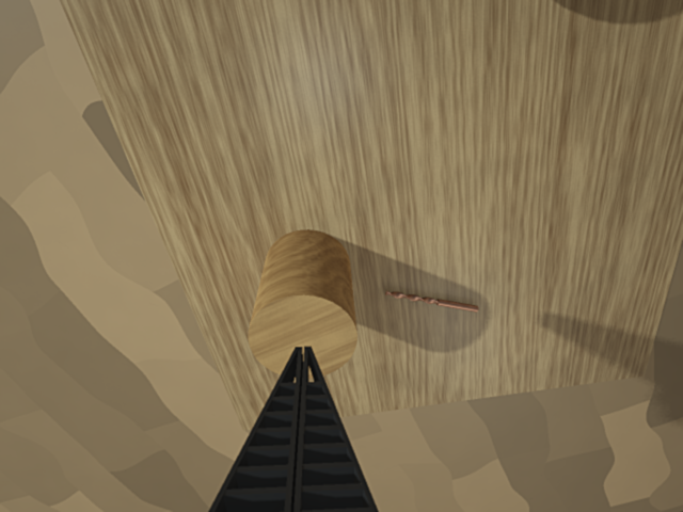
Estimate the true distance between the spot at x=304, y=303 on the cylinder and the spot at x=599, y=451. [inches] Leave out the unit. 13.8
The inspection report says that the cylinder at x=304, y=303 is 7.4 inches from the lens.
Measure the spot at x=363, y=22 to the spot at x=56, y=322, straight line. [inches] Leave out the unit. 10
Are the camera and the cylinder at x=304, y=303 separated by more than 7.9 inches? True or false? false
